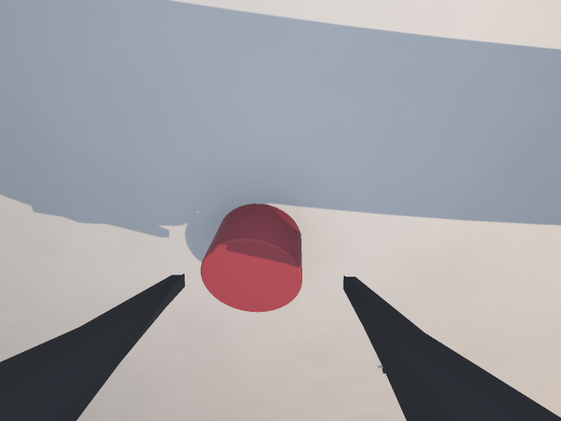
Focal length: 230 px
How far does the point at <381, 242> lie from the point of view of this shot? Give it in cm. 15.3 cm
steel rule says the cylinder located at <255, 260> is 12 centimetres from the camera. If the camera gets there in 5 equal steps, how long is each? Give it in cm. 2.4 cm
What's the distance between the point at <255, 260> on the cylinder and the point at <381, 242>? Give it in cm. 8.7 cm
